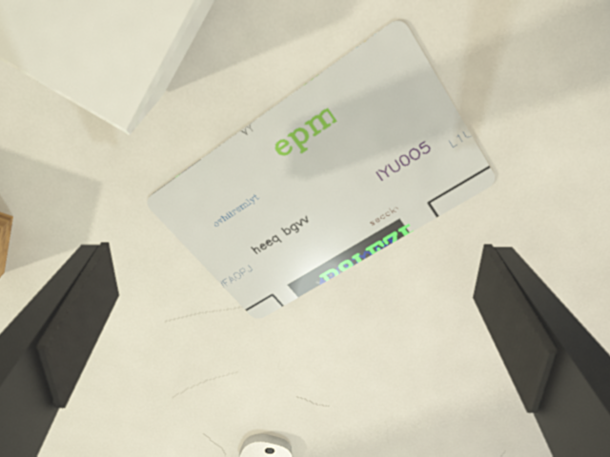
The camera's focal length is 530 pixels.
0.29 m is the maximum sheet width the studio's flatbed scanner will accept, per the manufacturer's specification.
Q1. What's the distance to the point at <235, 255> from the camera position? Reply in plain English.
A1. The distance from the camera to the point at <235, 255> is 0.162 m.

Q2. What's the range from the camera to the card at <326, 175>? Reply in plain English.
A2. Relative to the camera, the card at <326, 175> sits at a depth of 0.15 m.

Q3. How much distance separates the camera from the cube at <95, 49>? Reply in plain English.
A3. The camera is separated from the cube at <95, 49> by 0.101 m.

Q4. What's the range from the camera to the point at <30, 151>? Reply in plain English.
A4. Along the camera's viewing axis, the point at <30, 151> is 0.146 m out.

